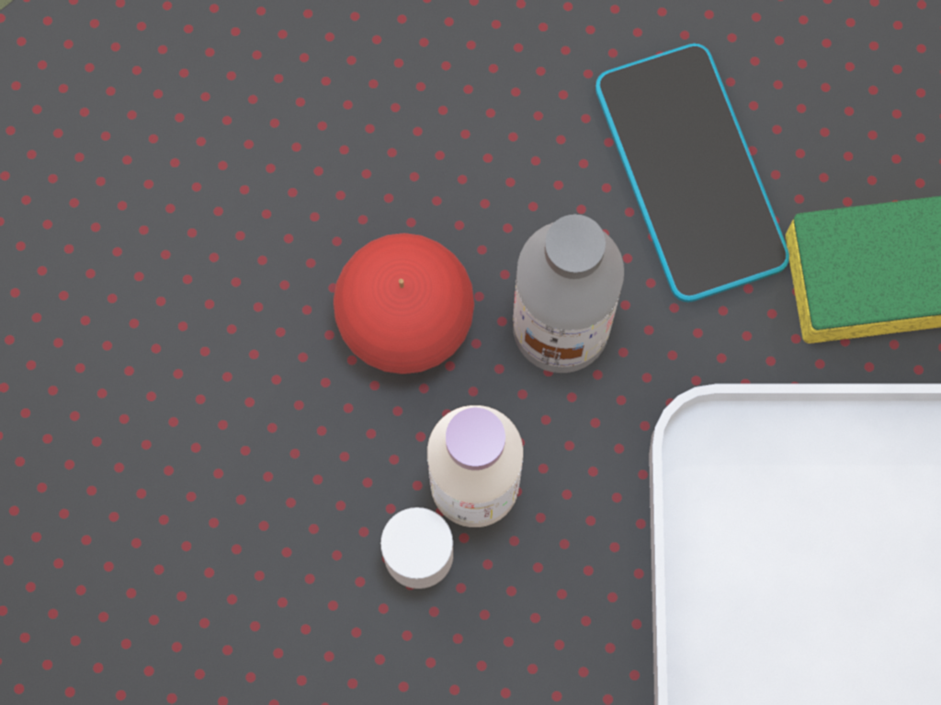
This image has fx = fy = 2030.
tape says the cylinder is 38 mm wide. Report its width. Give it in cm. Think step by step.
True size ≈ 3.8 cm, as given
There's nothing to calculate: the width is 3.8 cm.
